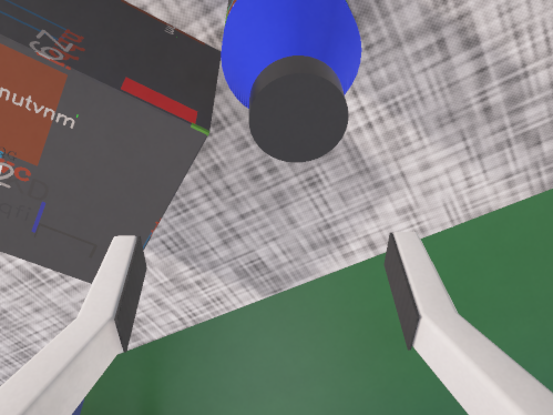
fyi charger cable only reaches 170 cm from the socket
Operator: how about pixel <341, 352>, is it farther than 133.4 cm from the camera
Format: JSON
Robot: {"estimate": true}
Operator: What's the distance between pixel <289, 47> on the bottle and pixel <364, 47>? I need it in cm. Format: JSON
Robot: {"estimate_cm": 15.5}
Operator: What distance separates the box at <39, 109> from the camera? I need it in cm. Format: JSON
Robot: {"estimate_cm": 21.7}
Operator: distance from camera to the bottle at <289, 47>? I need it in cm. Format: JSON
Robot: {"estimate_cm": 16.3}
